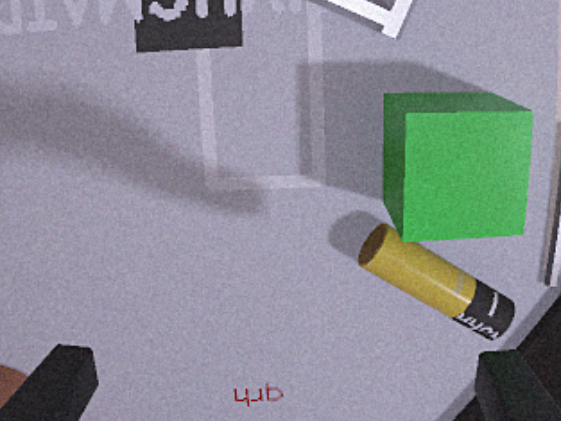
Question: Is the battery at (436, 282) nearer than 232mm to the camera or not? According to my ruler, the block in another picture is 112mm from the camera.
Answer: yes

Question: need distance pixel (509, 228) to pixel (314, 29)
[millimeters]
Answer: 73

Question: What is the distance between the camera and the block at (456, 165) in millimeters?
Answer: 133

